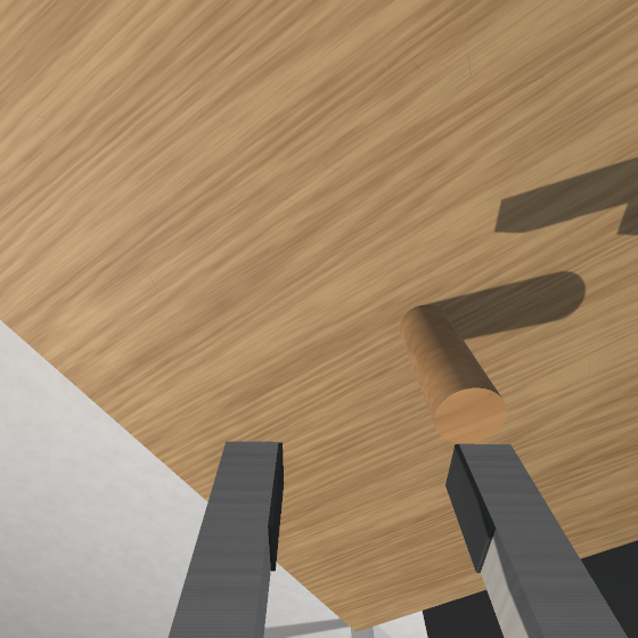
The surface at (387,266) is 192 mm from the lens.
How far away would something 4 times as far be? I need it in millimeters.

768 mm

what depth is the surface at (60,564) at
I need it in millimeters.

1581 mm

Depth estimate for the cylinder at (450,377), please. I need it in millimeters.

146 mm

